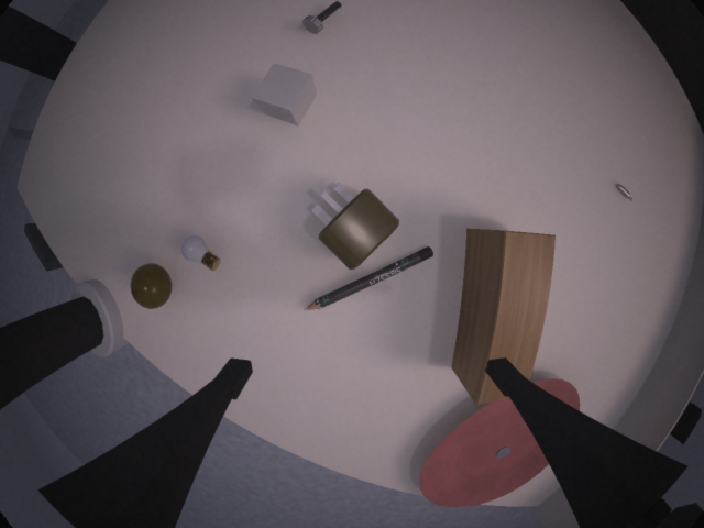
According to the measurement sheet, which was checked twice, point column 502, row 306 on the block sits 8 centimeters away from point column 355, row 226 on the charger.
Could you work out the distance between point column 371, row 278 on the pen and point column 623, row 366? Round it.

32 centimeters.

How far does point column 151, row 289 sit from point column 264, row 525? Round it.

207 centimeters.

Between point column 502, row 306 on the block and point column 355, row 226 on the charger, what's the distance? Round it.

8 centimeters.

